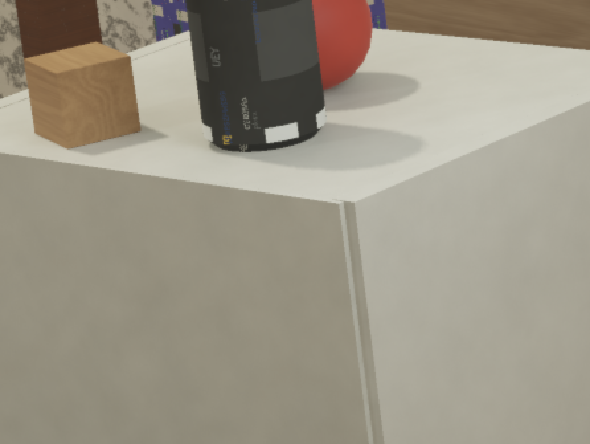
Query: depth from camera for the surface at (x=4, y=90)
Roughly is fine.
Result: Along the camera's viewing axis, the surface at (x=4, y=90) is 5.8 m out.
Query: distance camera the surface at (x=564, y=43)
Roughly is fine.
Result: In camera coordinates, the surface at (x=564, y=43) has a depth of 2.6 m.
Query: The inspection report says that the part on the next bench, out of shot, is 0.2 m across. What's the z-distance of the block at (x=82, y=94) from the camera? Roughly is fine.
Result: The range from the camera to the block at (x=82, y=94) is 1.9 m.
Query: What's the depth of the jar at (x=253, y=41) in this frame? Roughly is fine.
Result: The distance from the camera to the jar at (x=253, y=41) is 1.9 m.
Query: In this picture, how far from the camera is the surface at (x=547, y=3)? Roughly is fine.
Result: Measured from the camera, the surface at (x=547, y=3) is 2.6 m away.
